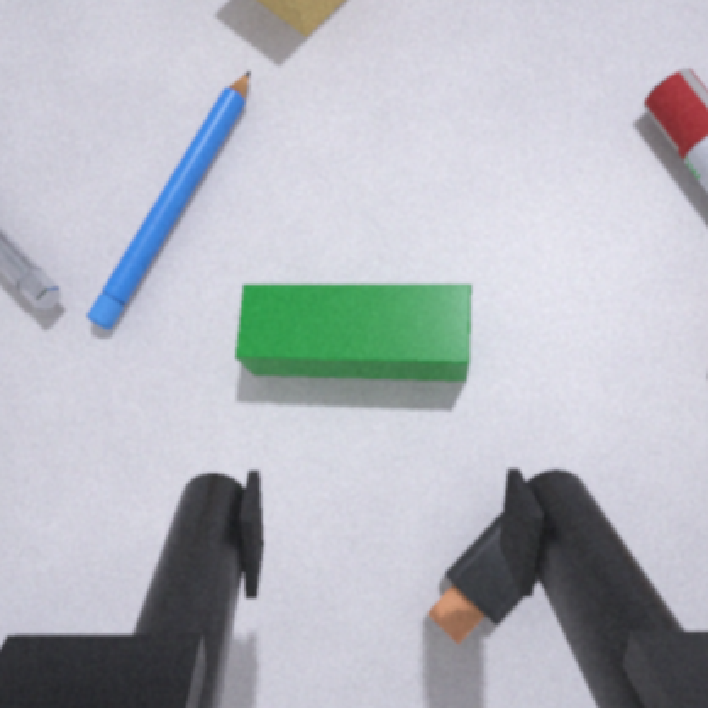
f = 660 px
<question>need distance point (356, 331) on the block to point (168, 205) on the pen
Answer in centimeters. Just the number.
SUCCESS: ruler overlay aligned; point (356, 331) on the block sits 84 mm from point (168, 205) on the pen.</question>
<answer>8.4</answer>
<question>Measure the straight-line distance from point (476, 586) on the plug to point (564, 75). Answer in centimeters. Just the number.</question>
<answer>16.4</answer>
